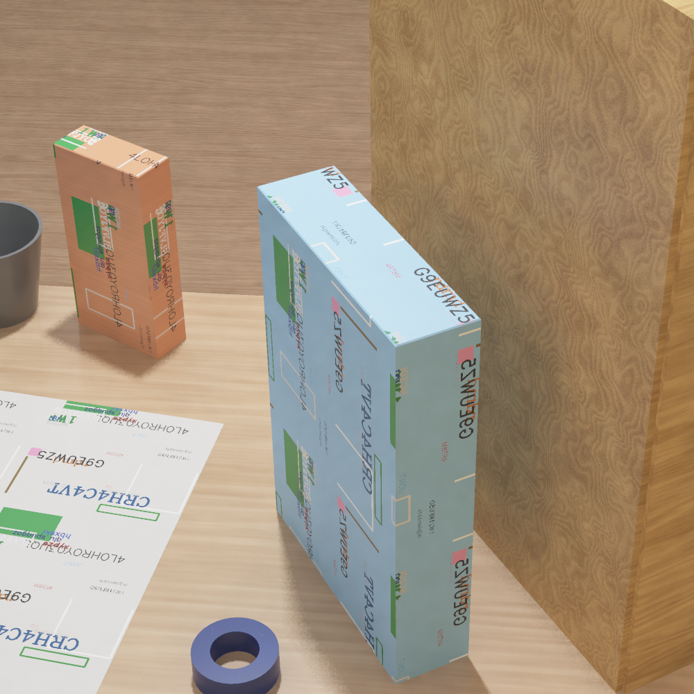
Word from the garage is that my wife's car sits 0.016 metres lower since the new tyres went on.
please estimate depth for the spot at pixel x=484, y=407 Around 1.108 metres
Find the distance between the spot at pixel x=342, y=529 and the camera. Around 1.08 metres
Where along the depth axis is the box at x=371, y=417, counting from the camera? Around 0.971 metres
